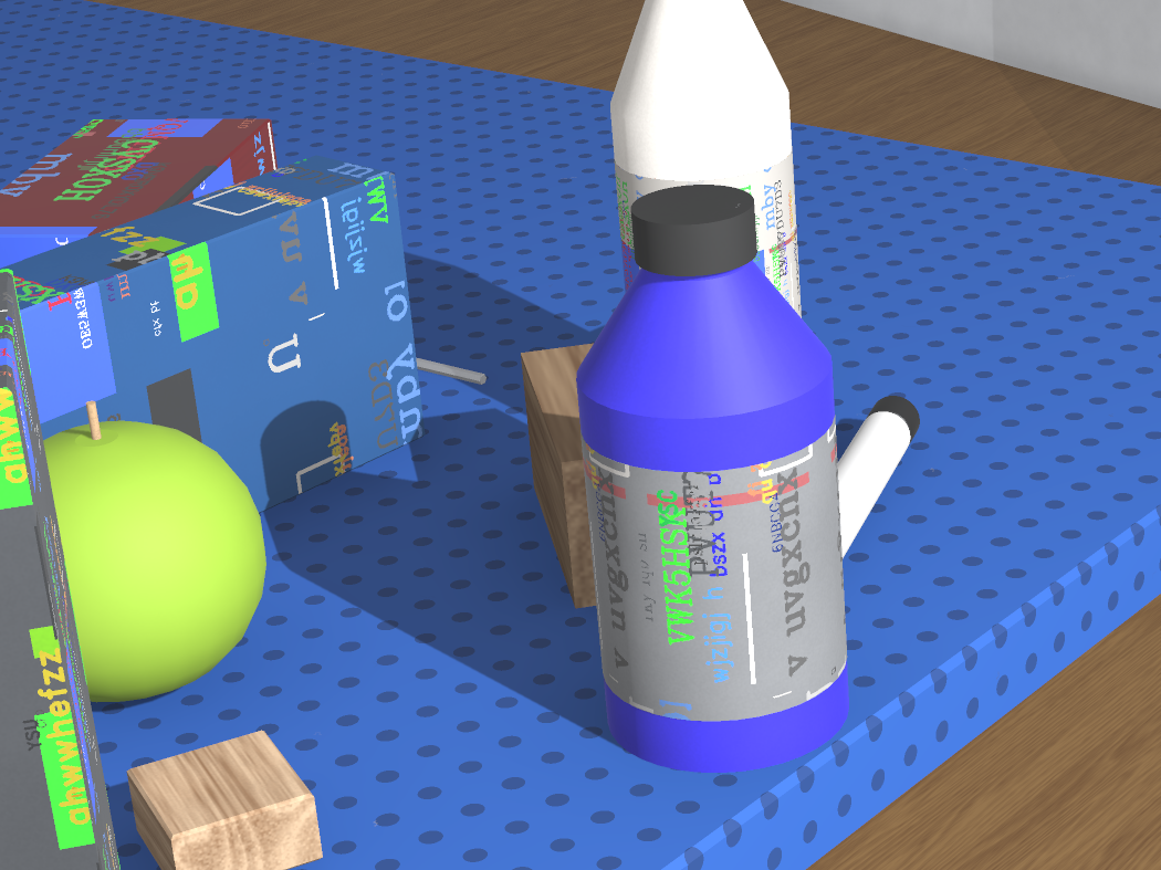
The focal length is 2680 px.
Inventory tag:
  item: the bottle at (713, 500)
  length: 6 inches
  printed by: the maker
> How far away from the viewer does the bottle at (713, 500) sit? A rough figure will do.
About 26 inches
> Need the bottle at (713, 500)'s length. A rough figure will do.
6 inches
